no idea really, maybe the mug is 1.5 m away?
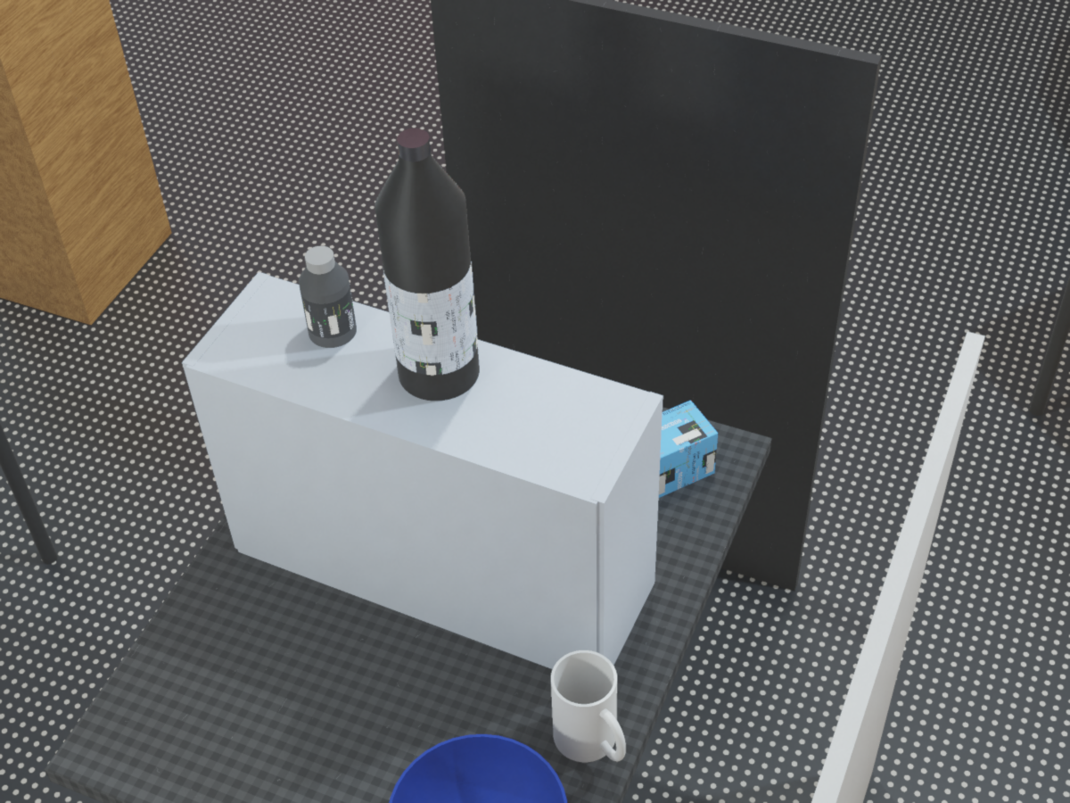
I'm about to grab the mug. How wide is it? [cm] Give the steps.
Distance from the camera ≈ 163.1 cm
Endpoints: (552, 707), (616, 704)
Apparent span = sqrt((616 - 552)^2 + (707 - 704)^2) = 64 px
Focal length ≈ 1530 px
True span = distance from the camera * apparent span / focal length = 163.1 * 64 / 1530 = 6.8 cm
